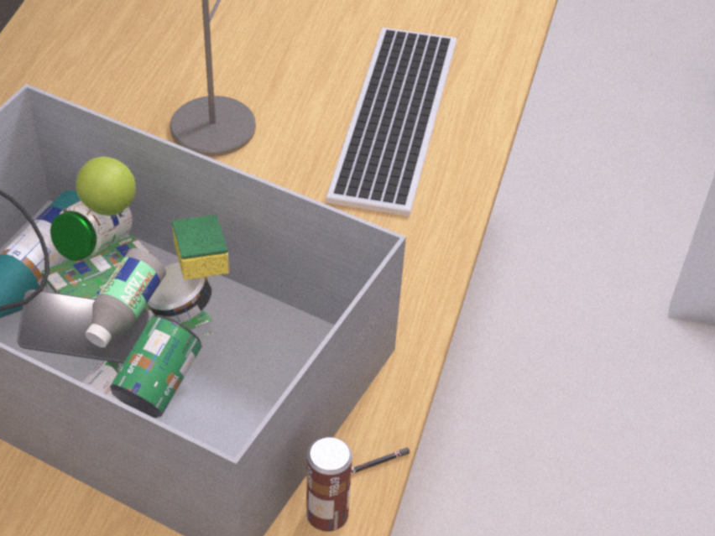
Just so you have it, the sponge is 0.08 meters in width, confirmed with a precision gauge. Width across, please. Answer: 0.08 meters
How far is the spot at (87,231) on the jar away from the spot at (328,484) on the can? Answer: 0.64 meters
